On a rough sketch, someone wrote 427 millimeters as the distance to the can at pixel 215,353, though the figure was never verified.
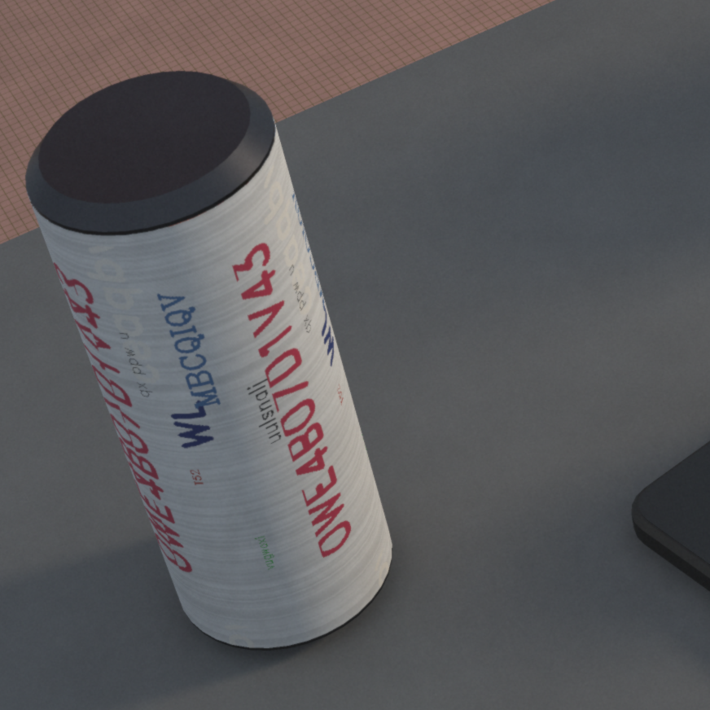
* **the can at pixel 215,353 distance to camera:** 474 millimeters
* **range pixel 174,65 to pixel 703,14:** 1818 millimeters
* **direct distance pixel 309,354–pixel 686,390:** 126 millimeters
